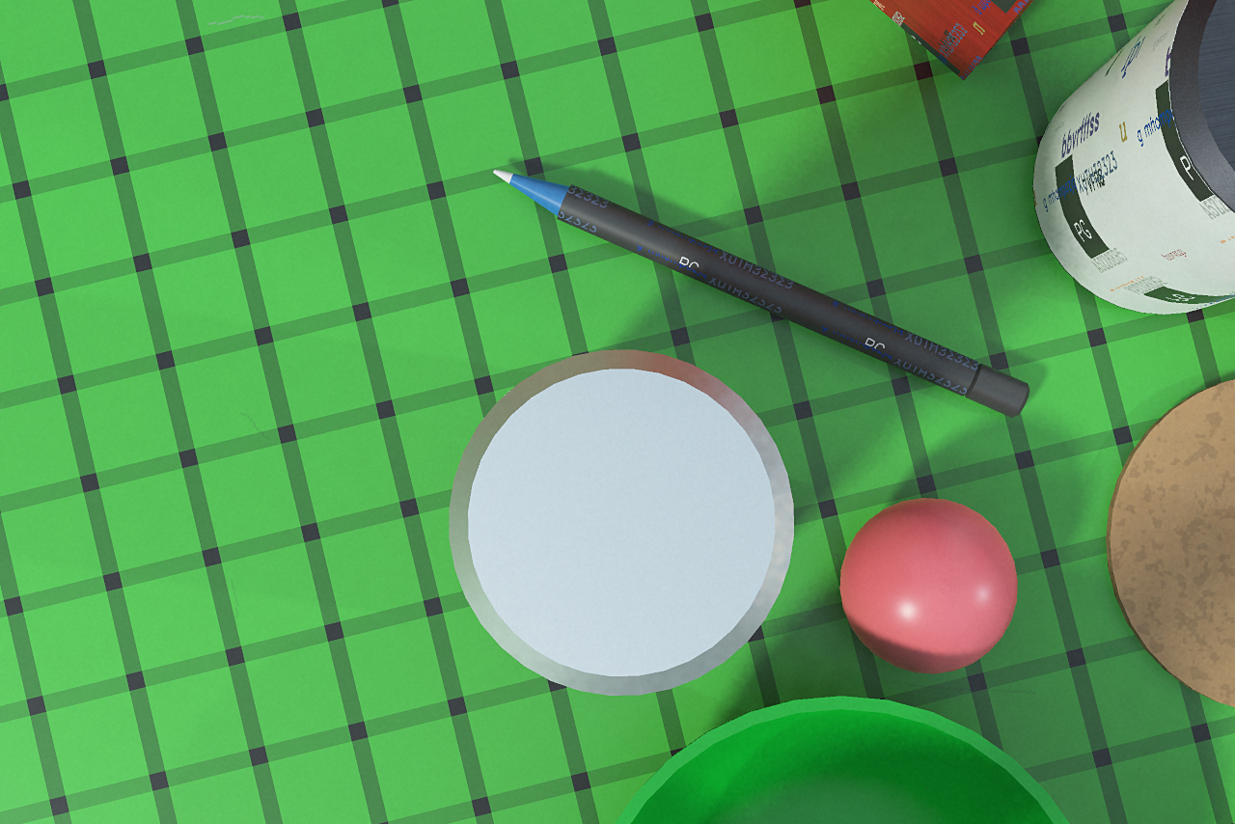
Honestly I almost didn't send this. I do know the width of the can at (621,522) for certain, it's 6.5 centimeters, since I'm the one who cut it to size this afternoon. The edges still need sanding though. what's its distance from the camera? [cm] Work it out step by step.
True size ≈ 6.5 cm (your figure)
Edges: (449, 522), (793, 522)
Size in pixels = 793 - 449 = 344 px
Focal length ≈ 1770 px
Distance from the camera = focal length × true size / size in pixels = 1770 × 6.5 / 344 = 33.4 cm
